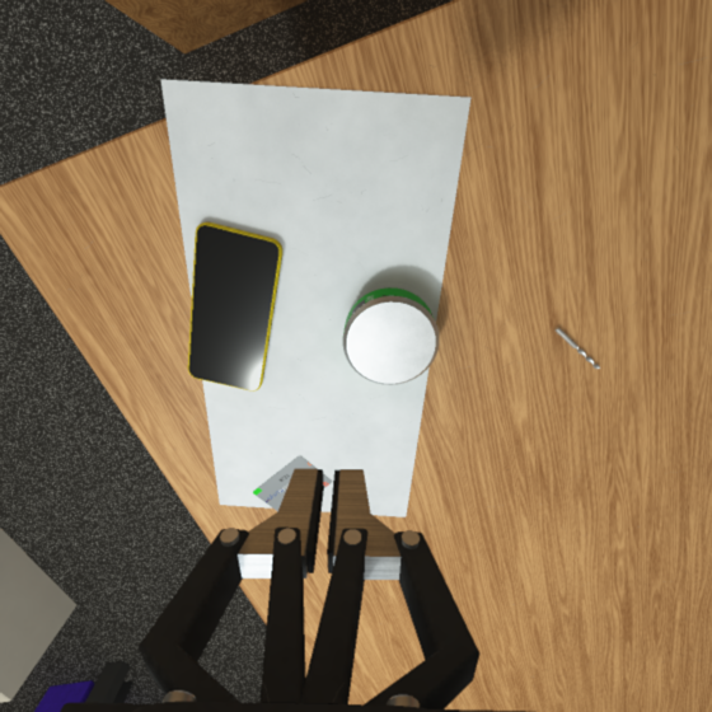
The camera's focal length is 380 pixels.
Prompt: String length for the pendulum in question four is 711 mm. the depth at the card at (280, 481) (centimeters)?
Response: 44.4 cm

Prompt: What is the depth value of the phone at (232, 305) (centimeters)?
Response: 34.4 cm

